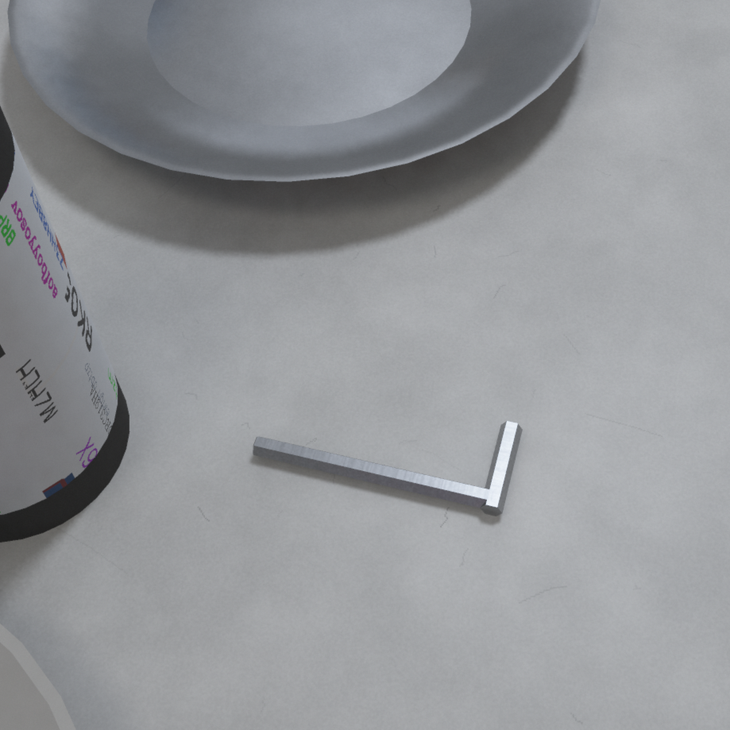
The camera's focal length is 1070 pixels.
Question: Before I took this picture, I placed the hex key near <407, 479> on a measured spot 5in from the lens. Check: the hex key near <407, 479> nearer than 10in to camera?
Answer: Yep

